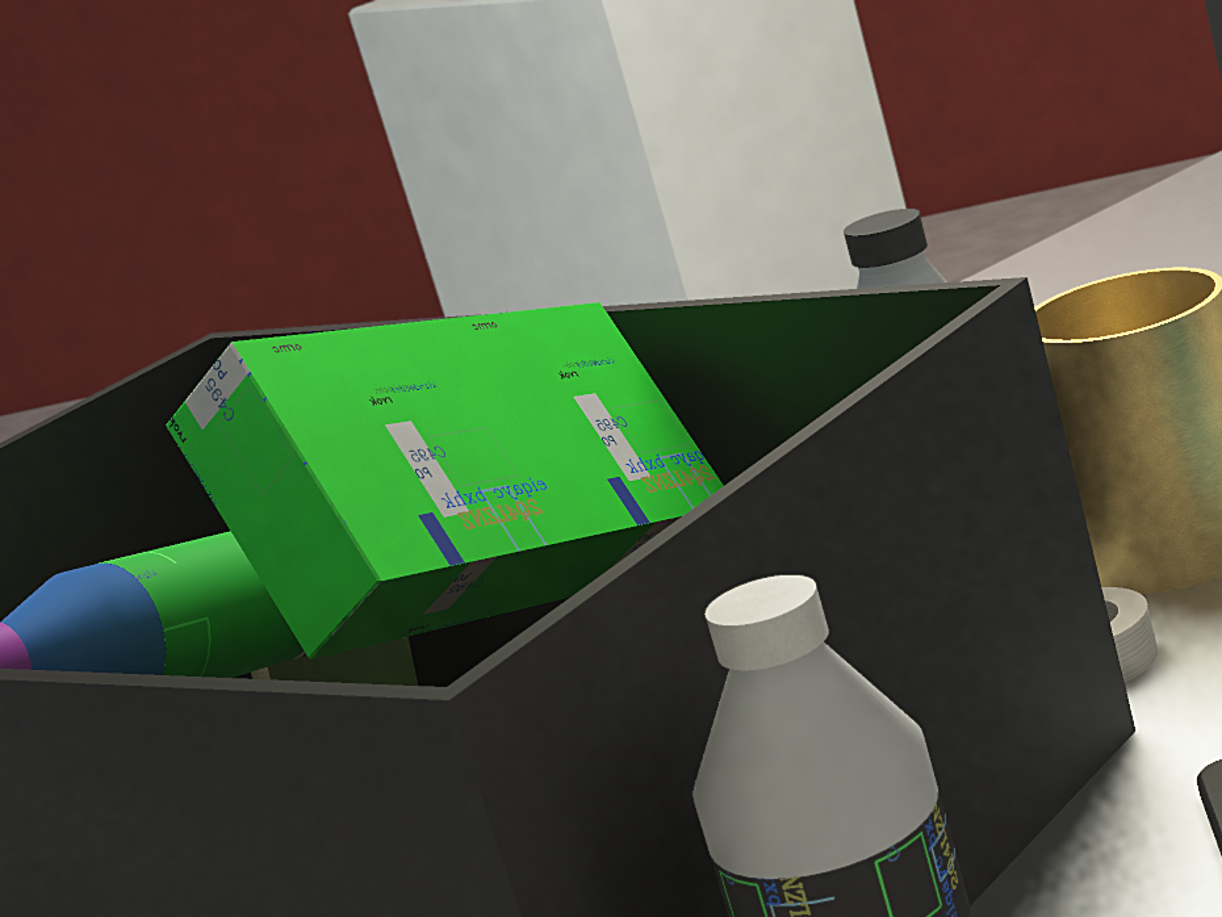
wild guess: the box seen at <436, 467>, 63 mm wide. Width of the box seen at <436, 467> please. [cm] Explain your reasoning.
Distance from the camera ≈ 89.0 cm
Edge pixels: (412, 322), (483, 616)
Span in the image = √((483 − 412)² + (616 − 322)²) = 302 px
Focal length ≈ 2690 px
Real span = distance from the camera × span in the image ÷ focal length = 89.0 × 302 ÷ 2690 = 10.0 cm
